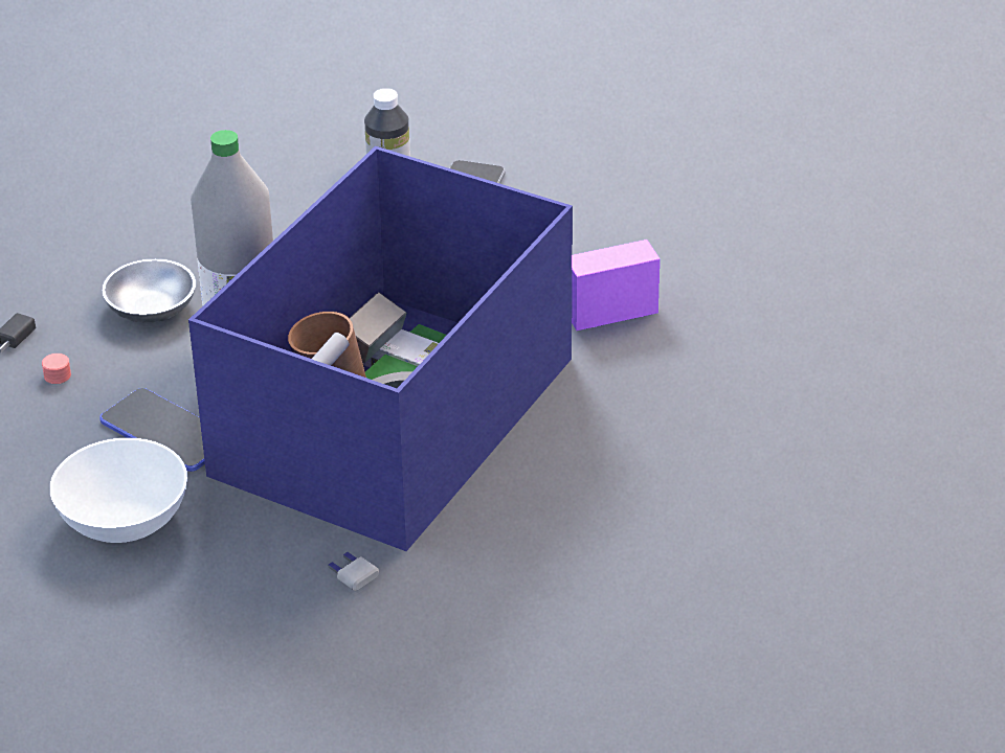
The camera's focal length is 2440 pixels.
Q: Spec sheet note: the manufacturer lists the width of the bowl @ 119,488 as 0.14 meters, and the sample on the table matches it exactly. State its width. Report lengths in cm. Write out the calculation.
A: Real size ≈ 14.0 cm (as stated)
Answer: 14.0 cm
